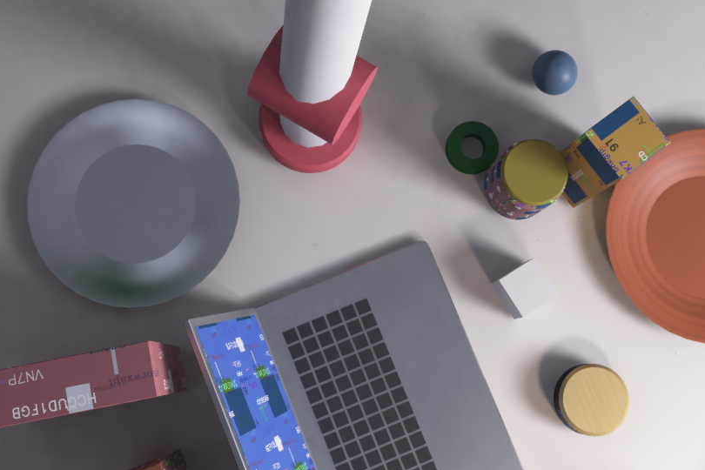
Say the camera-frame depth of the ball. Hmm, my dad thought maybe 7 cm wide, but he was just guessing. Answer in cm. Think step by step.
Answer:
Real span ≈ 5.5 cm
Edges: (532, 72), (577, 72)
Span in pixels = 577 - 532 = 45 px
Focal length ≈ 1050 px
Depth = focal length × real span / span in pixels = 1050 × 5.5 / 45 = 128.3 cm
